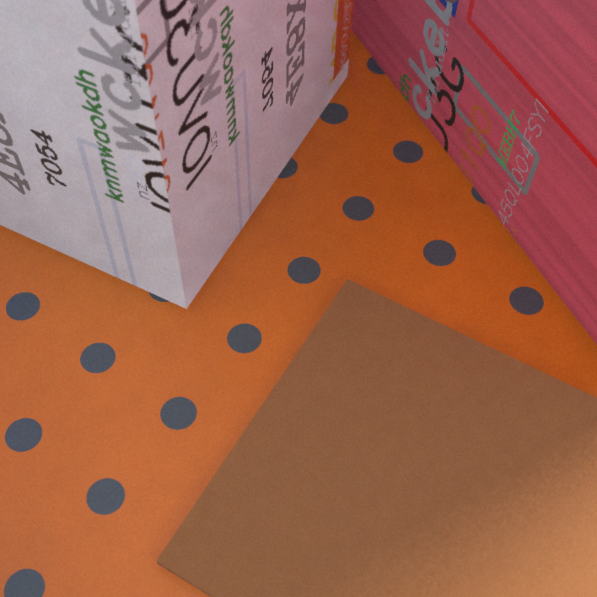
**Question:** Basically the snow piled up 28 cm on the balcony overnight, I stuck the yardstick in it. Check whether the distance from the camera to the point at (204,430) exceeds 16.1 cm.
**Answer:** yes

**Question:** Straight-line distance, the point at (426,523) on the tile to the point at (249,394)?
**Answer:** roughly 5 cm

